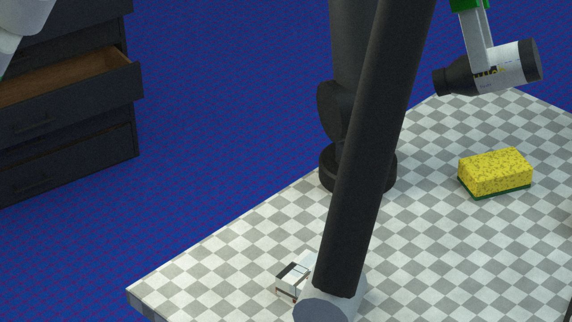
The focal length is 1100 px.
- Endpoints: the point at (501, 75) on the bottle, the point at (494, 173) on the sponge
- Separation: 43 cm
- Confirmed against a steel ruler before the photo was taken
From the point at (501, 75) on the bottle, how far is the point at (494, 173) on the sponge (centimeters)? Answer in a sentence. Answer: The segment joining the point at (501, 75) on the bottle and the point at (494, 173) on the sponge has a length of 43 cm.
